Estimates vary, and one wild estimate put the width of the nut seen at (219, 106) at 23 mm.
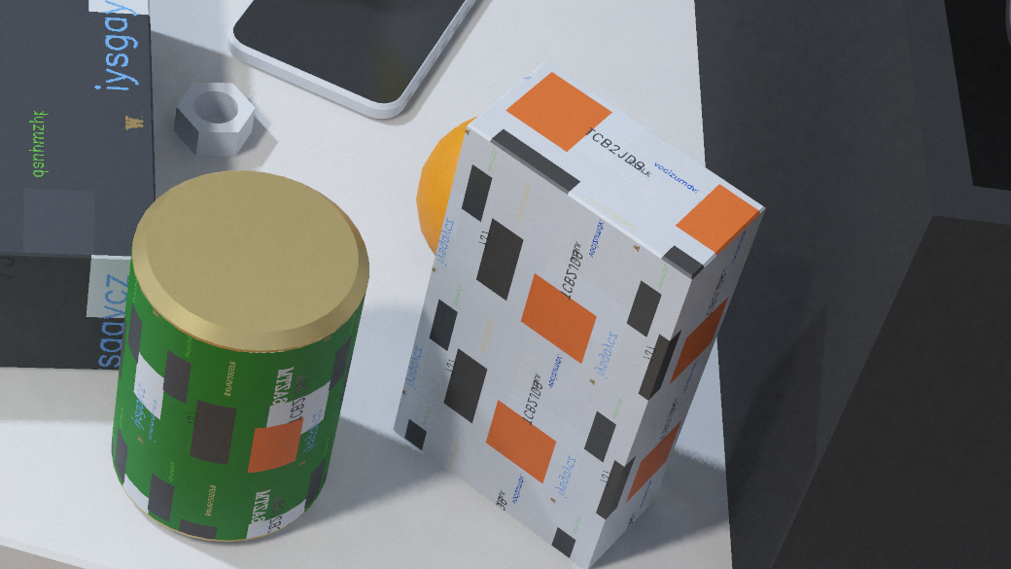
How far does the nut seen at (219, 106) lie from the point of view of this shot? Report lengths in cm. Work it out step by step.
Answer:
Real span: about 2.9 cm
Endpoints: (175, 119), (253, 119)
Span in the image = 253 - 175 = 78 px
Focal length: about 2580 px
Distance = focal length * real span / span in the image = 2580 * 2.9 / 78 = 95.9 cm
